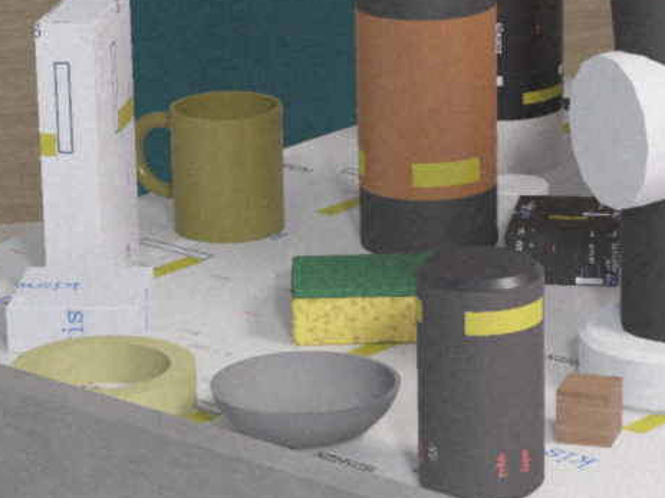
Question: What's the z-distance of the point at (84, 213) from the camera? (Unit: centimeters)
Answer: 218 centimetres

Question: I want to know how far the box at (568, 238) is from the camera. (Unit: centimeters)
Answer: 217 centimetres

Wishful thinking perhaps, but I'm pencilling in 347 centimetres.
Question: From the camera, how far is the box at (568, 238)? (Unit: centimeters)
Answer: 217 centimetres

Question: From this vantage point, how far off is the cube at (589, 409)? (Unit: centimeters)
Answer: 191 centimetres

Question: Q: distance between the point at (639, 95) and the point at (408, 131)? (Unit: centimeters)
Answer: 32 centimetres

